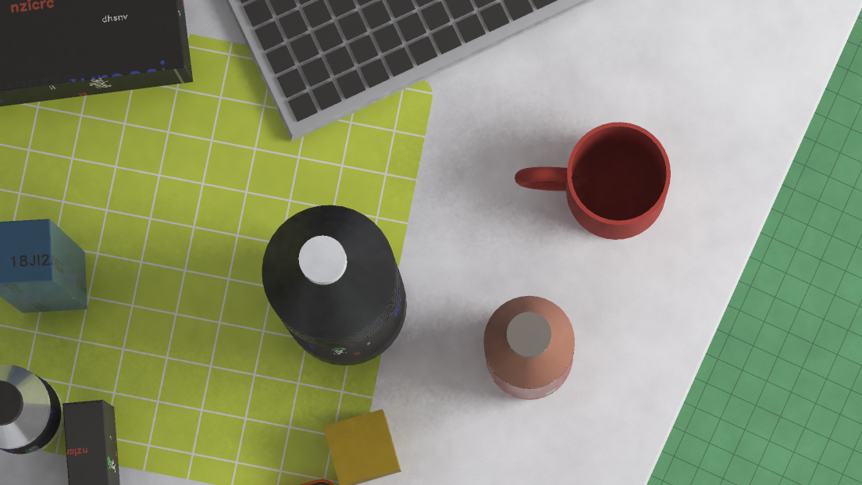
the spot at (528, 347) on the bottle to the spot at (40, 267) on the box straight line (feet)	1.1
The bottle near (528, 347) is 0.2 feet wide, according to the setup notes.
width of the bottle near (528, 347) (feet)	0.2
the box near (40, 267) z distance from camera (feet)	8.6
